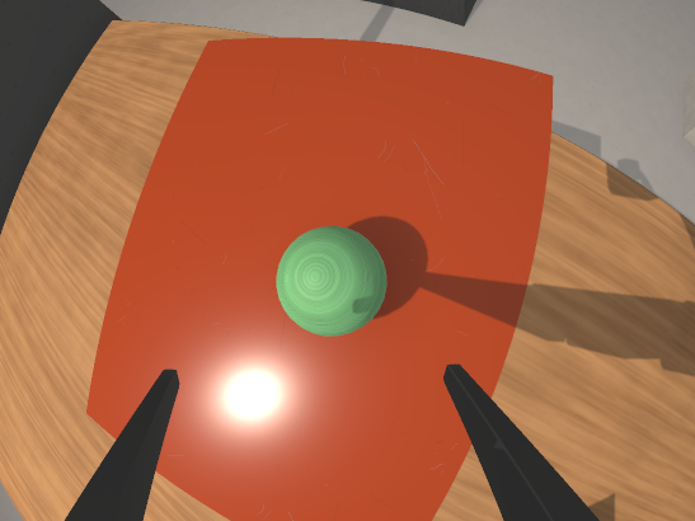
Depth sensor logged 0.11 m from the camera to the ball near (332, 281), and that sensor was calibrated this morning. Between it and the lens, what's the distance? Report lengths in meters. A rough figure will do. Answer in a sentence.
It's 0.11 m, as stated.

